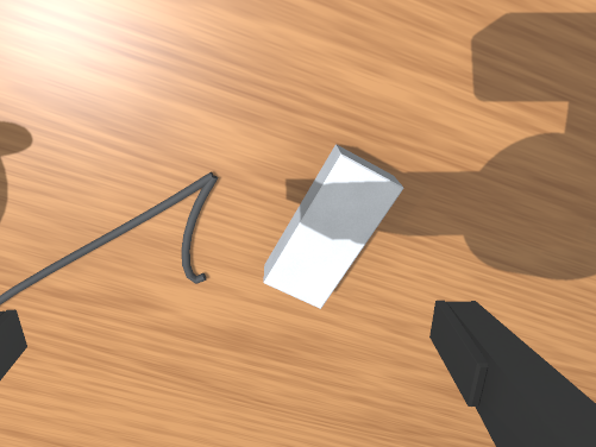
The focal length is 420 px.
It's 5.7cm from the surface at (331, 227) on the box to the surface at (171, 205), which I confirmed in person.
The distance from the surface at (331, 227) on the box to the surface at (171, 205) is 5.7cm.
